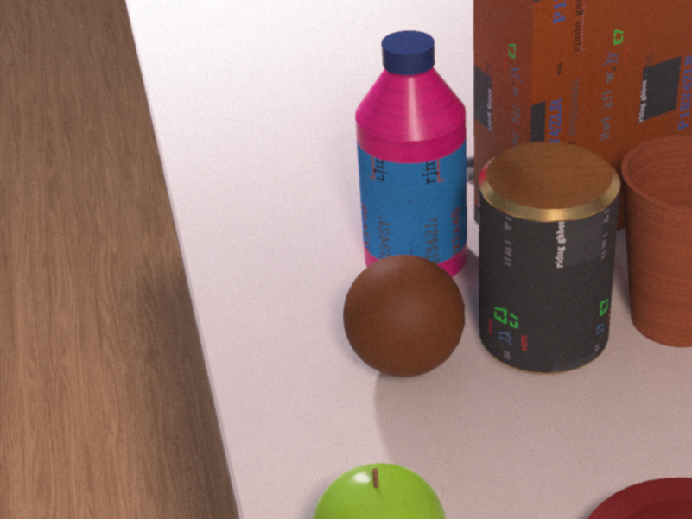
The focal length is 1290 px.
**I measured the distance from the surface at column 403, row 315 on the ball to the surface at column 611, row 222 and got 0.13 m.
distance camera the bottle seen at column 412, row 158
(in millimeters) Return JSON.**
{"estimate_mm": 802}

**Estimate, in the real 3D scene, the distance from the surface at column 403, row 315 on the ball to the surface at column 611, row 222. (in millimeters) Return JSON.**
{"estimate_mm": 130}

